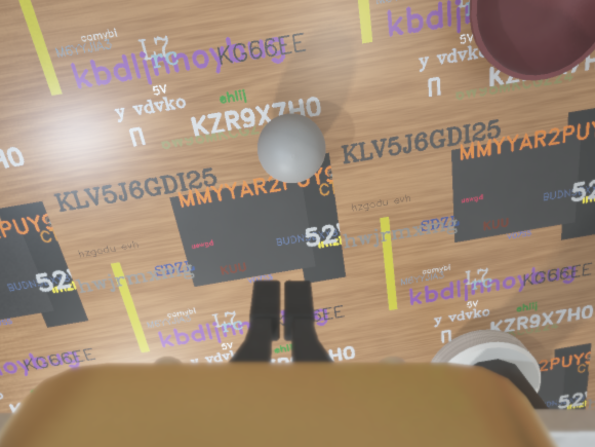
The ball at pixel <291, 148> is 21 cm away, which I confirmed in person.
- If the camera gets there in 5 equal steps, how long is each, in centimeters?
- 4.2 cm
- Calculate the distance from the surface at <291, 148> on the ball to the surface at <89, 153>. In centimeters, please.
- 10.7 cm
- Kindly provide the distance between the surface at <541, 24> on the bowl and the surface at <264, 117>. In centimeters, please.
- 14.2 cm
